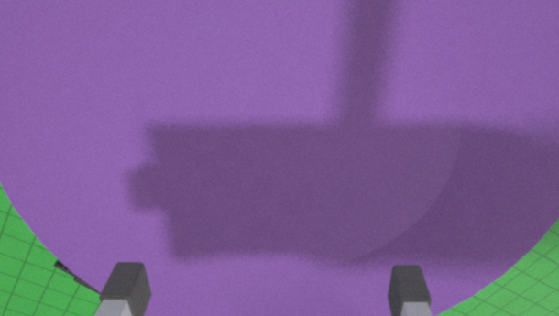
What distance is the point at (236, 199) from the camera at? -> 8.5 in
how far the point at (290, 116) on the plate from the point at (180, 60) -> 2.1 in
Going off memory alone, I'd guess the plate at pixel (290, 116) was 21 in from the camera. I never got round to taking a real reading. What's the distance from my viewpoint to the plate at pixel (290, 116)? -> 7.4 in
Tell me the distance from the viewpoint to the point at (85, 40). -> 6.5 in
